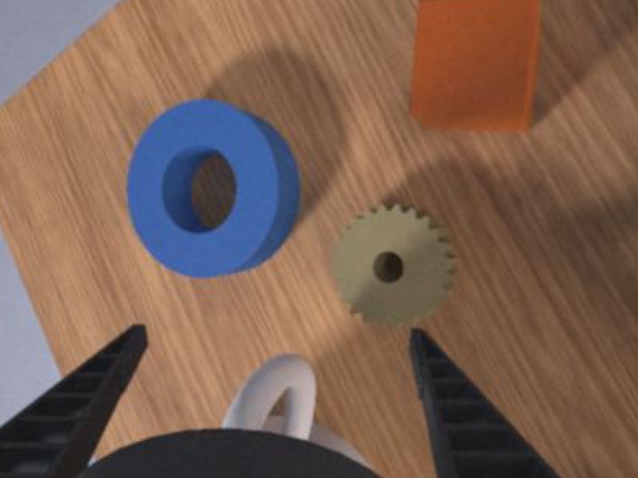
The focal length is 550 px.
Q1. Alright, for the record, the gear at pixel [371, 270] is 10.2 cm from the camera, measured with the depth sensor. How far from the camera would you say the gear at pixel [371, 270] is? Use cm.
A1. 10.2 cm

